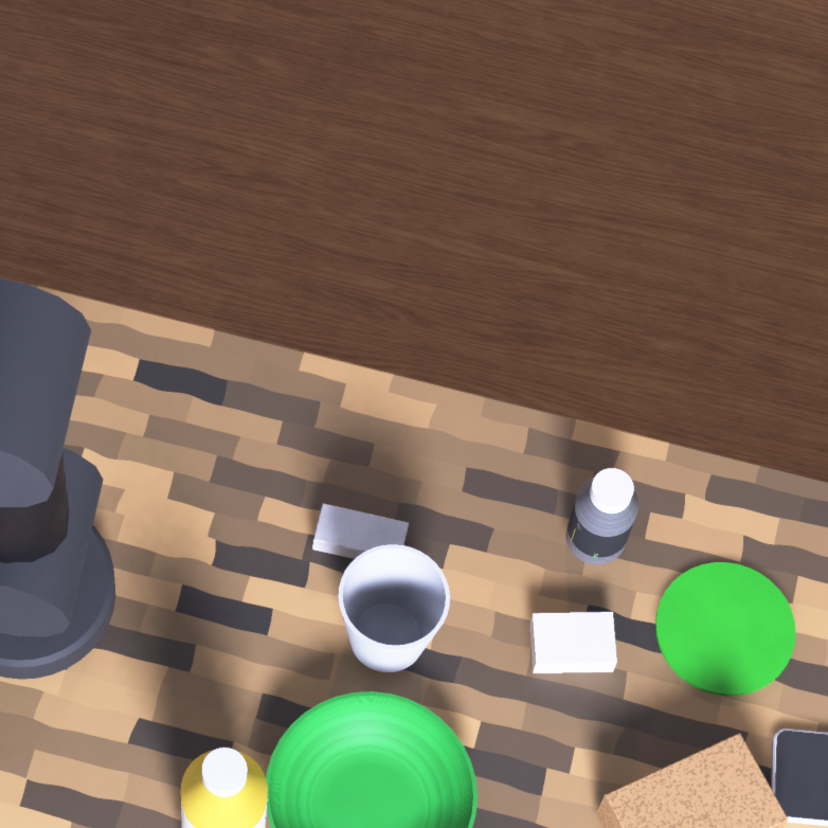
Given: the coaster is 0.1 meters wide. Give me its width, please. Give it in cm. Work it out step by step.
Real span ≈ 10.0 cm (from the question)
So the width is 10.0 cm.
